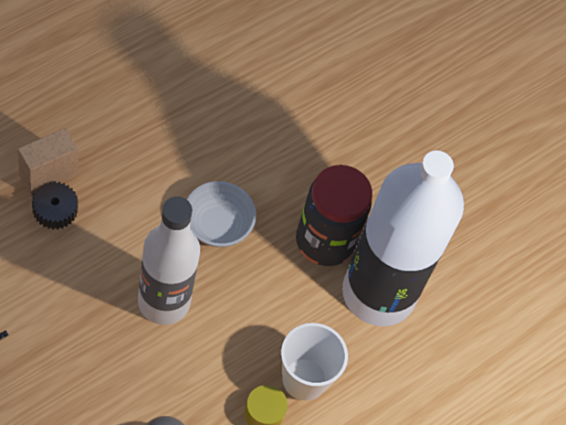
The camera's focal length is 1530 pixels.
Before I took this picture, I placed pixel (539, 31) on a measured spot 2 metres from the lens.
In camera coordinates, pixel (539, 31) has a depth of 2 metres.
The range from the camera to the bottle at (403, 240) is 1.59 metres.
